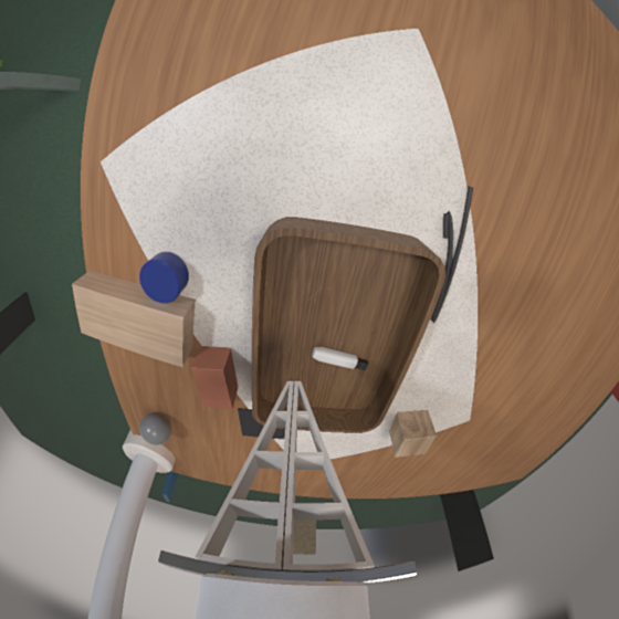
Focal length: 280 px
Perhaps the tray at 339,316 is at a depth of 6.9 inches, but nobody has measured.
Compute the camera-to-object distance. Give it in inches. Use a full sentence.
Seen from the camera, the tray at 339,316 lies at a depth of 8.8 inches.

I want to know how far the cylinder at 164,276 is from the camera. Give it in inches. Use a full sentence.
The camera sees the cylinder at 164,276 at a depth of 7.3 inches.

